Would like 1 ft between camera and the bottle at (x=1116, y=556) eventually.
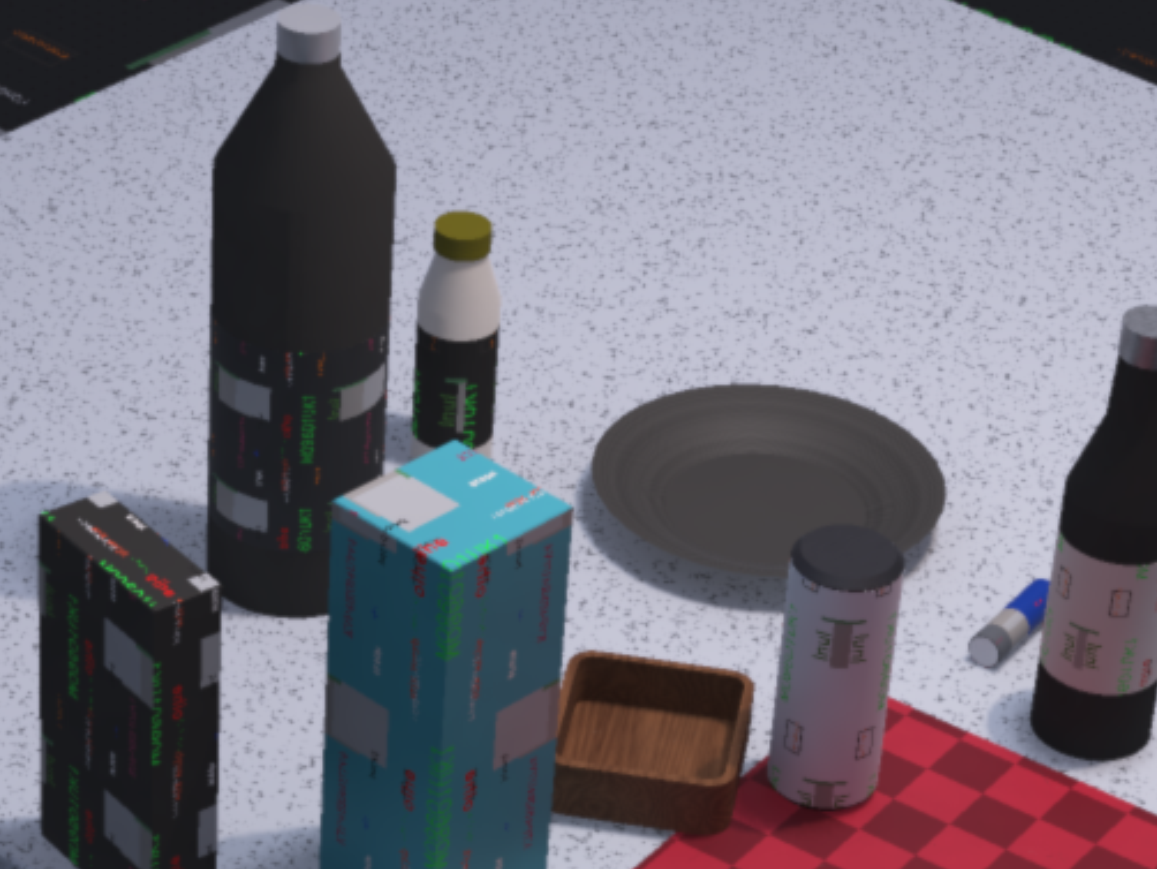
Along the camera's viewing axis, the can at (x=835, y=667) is 7 ft out.
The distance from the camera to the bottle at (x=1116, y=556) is 7 ft.
